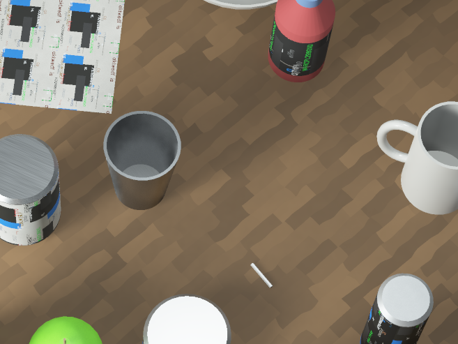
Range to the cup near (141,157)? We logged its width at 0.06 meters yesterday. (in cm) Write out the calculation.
Real size = 6.0 cm (from the question)
Edges: (104, 146), (173, 172)
Size in the image = sqrt((173 - 104)^2 + (172 - 146)^2) = 74 px
Focal length: about 1810 px
Depth = focal length * real size / size in the image = 1810 * 6.0 / 74 = 146.8 cm
